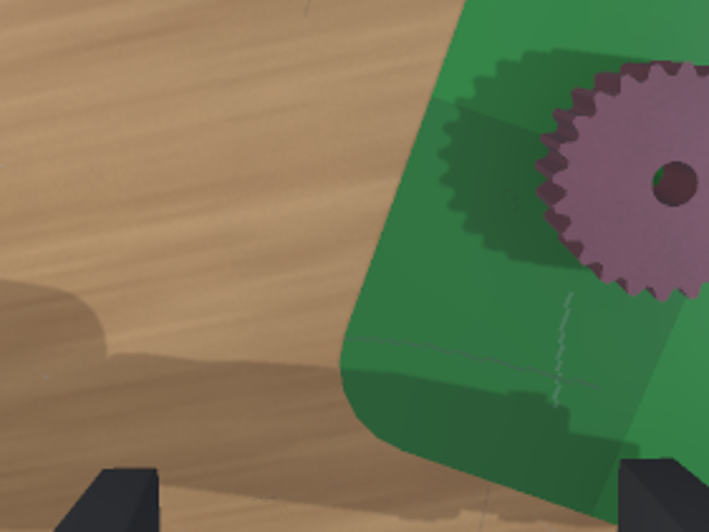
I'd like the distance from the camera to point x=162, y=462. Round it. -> Approximately 16 centimeters.
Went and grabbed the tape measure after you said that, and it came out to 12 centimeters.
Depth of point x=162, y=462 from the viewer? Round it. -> The camera is 12 centimeters from point x=162, y=462.
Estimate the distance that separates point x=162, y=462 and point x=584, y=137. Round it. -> Straight line: 6 centimeters.
